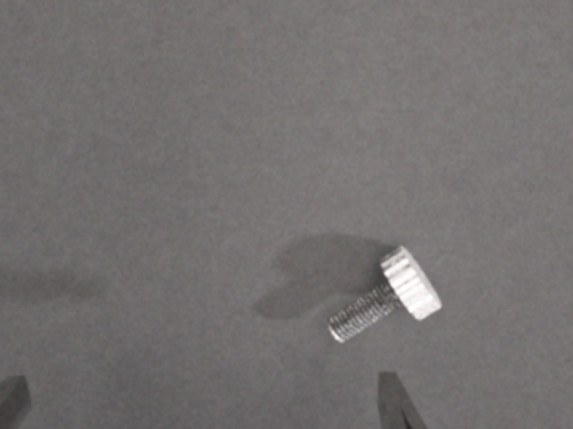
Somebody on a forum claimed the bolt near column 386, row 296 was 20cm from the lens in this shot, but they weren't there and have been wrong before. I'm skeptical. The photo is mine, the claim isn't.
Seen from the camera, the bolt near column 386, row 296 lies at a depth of 14cm.
